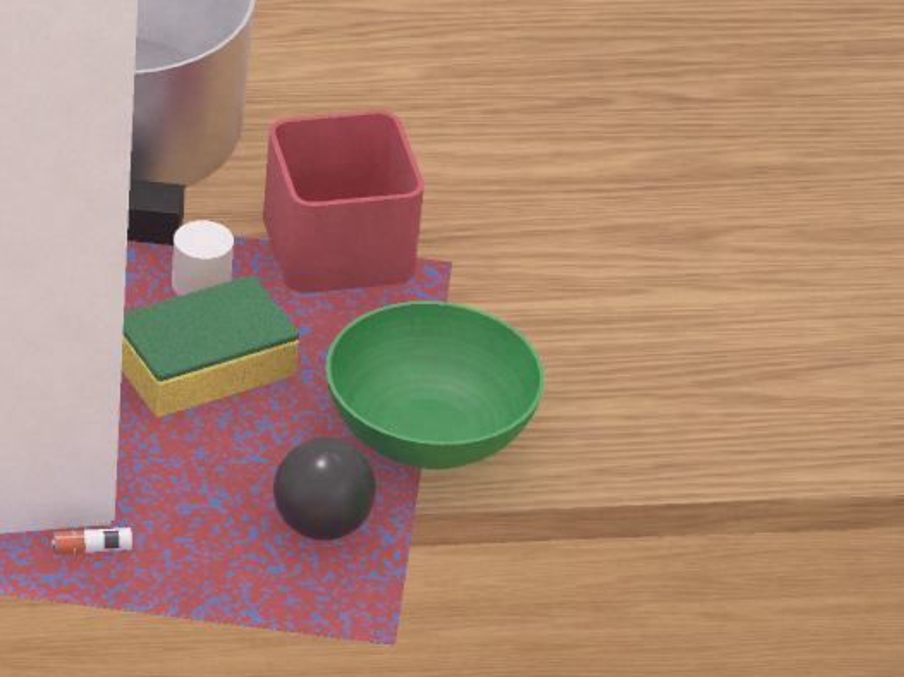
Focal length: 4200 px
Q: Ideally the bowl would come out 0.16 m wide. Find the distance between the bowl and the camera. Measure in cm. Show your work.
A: Real span ≈ 14.2 cm
Edges: (329, 384), (543, 384)
Apparent span = 543 - 329 = 214 px
Distance from the camera = focal length · real span / apparent span = 4200 · 14.2 / 214 = 278.7 cm
